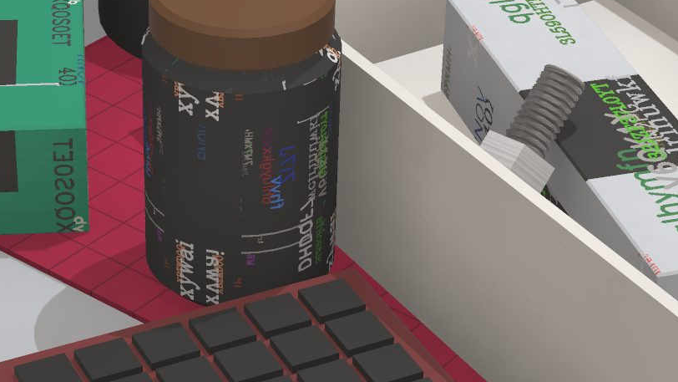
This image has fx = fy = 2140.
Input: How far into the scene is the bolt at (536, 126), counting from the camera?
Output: About 70.7 cm.
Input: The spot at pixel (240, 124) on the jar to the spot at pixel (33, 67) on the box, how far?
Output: About 12 cm.
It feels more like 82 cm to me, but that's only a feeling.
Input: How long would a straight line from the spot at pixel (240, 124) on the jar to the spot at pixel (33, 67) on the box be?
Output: About 12 cm.
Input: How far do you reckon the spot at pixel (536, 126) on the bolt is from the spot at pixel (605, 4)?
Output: About 19.2 cm.
